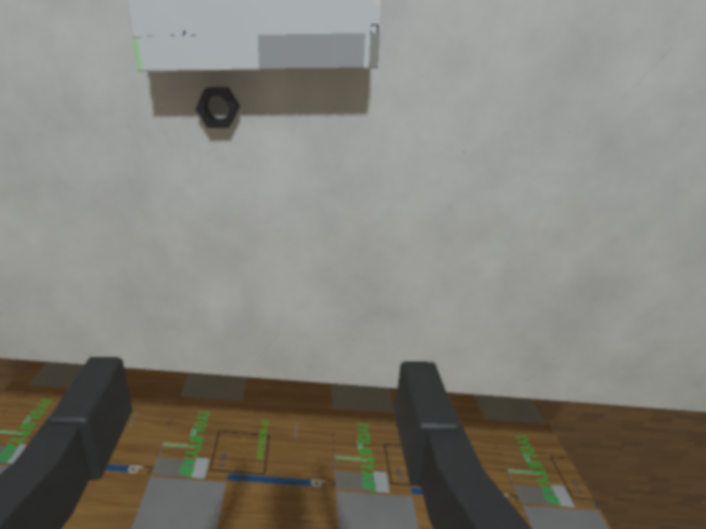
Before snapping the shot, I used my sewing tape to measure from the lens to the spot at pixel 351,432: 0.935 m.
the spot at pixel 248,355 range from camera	0.522 m
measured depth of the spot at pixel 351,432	0.935 m
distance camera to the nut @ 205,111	0.398 m
